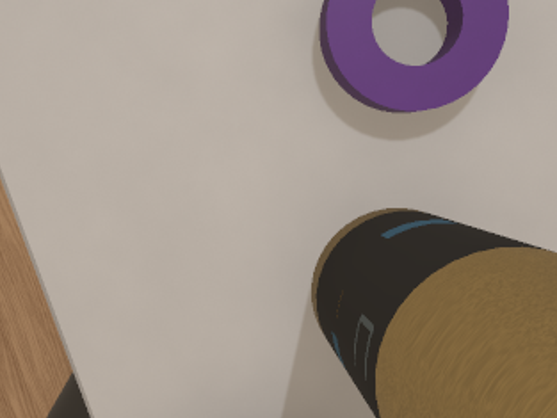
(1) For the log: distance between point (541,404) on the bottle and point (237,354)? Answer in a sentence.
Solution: In the real scene, point (541,404) on the bottle and point (237,354) are separated by 0.184 meters, point to point.
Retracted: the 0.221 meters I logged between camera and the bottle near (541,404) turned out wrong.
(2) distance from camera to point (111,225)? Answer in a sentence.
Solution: Point (111,225) has a depth from the camera of 0.315 meters.
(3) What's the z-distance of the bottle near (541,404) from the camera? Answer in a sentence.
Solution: Seen from the camera, the bottle near (541,404) lies at a depth of 0.153 meters.
